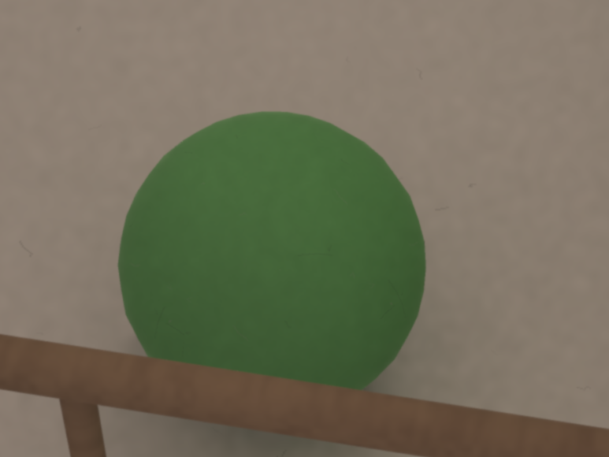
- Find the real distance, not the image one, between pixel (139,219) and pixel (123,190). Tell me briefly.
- ~68 mm
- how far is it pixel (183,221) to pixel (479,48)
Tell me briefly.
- Just about 132 mm.
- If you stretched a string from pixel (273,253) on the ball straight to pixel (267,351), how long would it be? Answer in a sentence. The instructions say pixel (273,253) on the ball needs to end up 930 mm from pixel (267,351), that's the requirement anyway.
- My estimate is 17 mm.
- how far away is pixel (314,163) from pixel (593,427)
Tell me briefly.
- Approximately 102 mm.
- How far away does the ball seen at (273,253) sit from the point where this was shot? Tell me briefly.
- Somewhere near 260 mm.
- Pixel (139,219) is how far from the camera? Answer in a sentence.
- It's roughly 274 mm from the lens.
